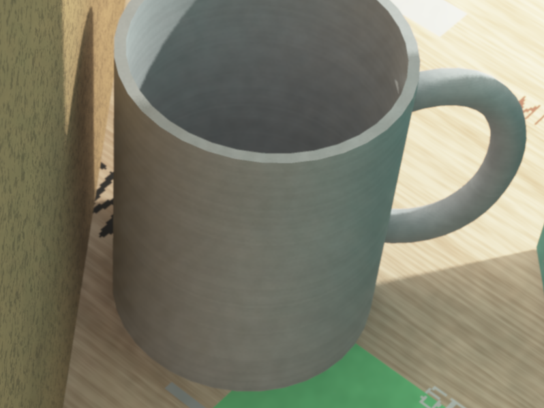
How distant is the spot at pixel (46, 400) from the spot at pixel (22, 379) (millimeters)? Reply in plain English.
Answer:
Around 55 millimeters.
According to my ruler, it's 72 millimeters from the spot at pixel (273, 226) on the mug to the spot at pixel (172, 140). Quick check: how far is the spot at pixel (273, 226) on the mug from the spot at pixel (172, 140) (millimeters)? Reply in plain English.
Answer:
I'll go with the given 72 millimeters.
